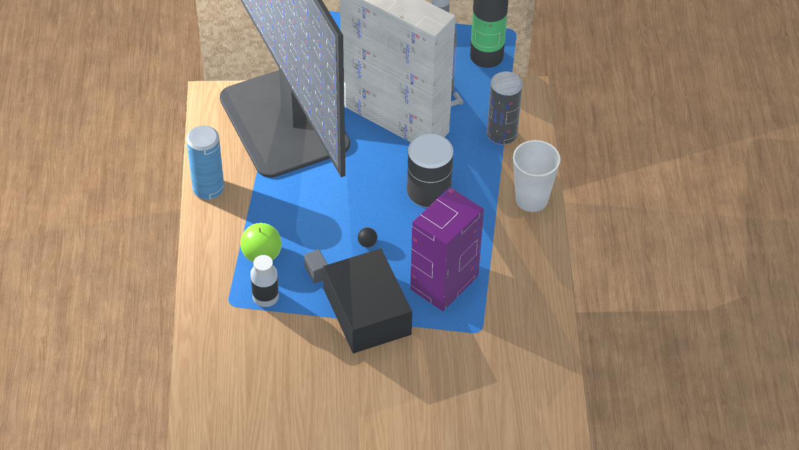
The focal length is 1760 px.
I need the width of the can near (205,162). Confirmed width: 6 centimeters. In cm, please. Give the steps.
Actual size = 6.0 cm, as given
No estimate is needed, so the answer is 6.0 cm.
